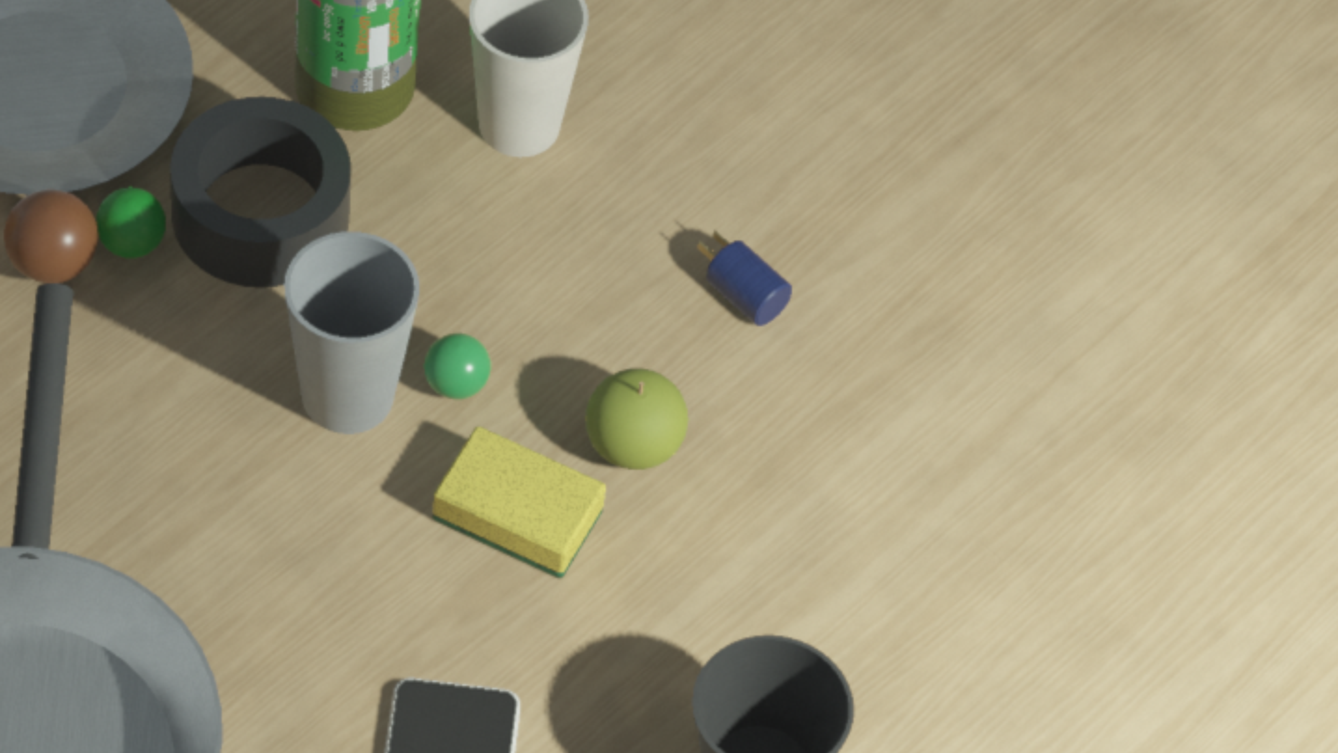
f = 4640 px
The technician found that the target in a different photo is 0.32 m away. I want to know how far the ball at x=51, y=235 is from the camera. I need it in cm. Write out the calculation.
True size ≈ 5.5 cm
Endpoints: (4, 236), (95, 236)
Apparent size = 95 − 4 = 91 px
Distance = focal length × true size / apparent size = 4640 × 5.5 / 91 = 280.4 cm
